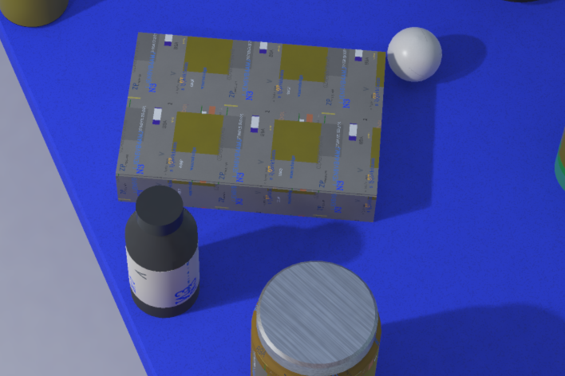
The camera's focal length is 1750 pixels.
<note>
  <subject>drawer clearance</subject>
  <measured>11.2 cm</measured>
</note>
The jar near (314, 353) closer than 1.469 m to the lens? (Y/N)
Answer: Y
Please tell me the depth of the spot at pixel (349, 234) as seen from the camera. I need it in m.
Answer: About 1.217 m from the camera.
